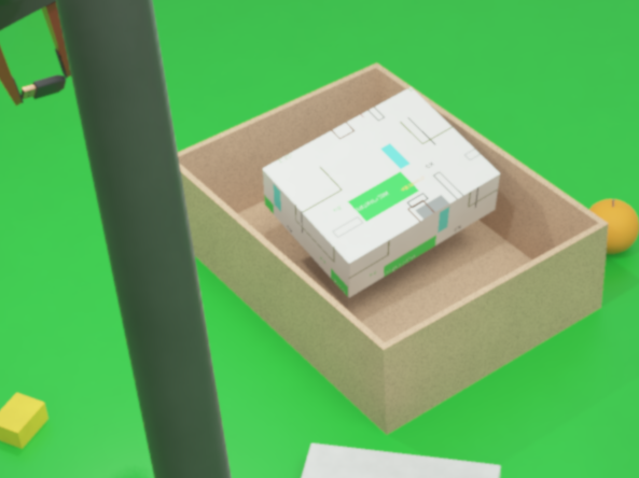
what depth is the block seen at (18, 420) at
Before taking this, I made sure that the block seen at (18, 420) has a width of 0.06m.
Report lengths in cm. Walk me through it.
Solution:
Real size = 6.0 cm (as stated)
Edges: (2, 439), (36, 400)
Size in pixels = √((36 - 2)² + (439 - 400)²) = 52 px
Focal length ≈ 1510 px
Depth = focal length · real size / size in pixels = 1510 · 6.0 / 52 = 174.2 cm
